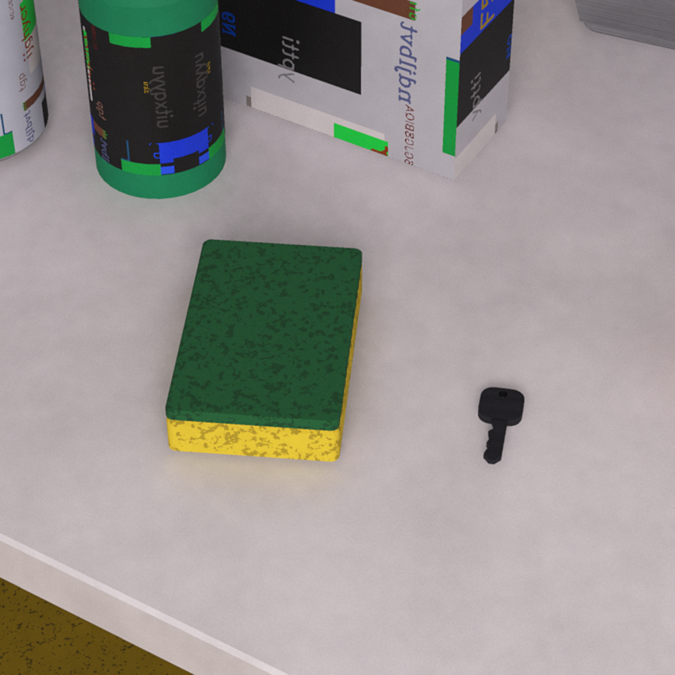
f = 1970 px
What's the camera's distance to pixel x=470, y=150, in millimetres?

996

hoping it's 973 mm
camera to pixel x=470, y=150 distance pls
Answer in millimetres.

996

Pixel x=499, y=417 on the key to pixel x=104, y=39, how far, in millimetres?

258

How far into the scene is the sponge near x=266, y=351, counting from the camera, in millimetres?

864

